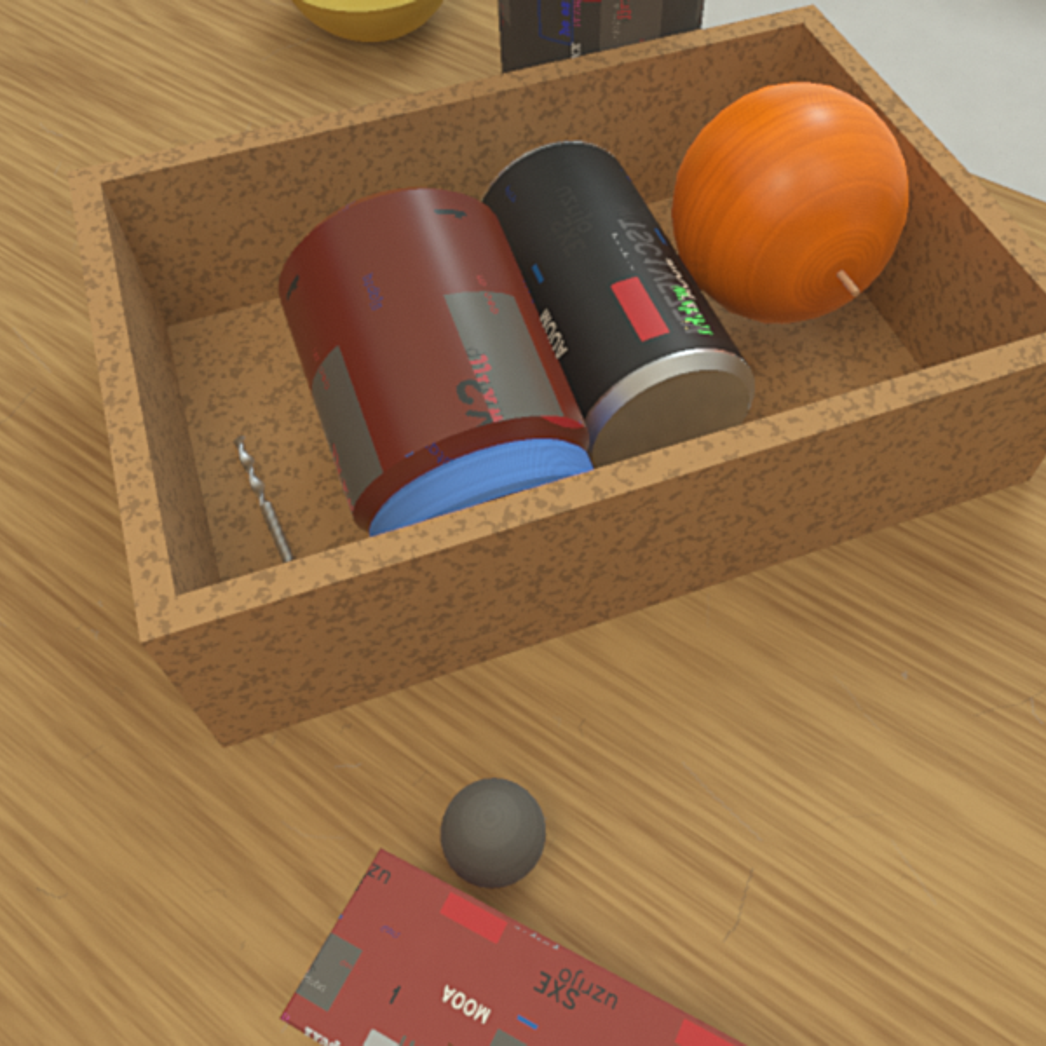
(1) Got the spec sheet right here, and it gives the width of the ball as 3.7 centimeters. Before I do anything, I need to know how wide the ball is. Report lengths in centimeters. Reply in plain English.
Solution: 3.7 centimeters
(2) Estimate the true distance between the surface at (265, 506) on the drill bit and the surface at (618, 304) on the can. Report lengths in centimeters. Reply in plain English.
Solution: I get 18.3 centimeters.
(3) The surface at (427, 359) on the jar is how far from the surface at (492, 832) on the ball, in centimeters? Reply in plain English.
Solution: I get 16.9 centimeters.
